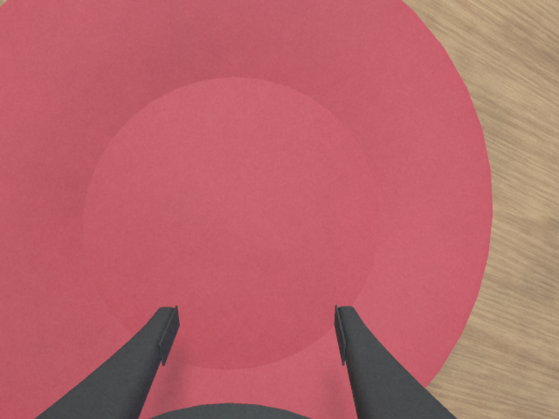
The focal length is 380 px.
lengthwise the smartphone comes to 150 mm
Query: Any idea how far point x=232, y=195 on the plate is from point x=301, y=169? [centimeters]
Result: The direct distance between point x=232, y=195 on the plate and point x=301, y=169 works out to 3.2 centimetres.
